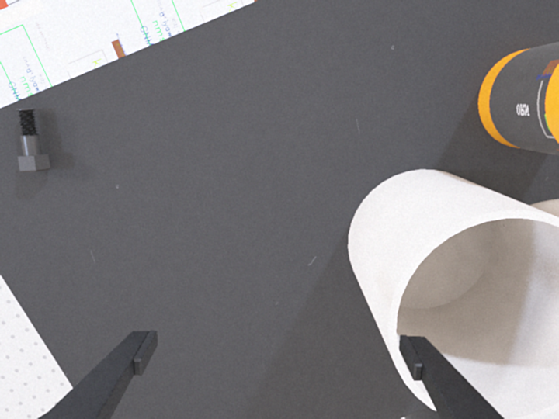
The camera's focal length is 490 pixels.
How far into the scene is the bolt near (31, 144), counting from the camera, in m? 0.28 m
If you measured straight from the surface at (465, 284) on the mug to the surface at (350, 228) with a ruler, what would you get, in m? 0.08 m
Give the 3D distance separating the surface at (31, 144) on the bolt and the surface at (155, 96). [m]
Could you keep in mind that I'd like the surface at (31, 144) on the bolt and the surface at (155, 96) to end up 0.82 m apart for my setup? 0.07 m
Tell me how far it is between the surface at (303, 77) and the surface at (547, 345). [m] 0.18 m
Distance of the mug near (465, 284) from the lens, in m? 0.3 m
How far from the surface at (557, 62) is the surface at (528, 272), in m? 0.1 m
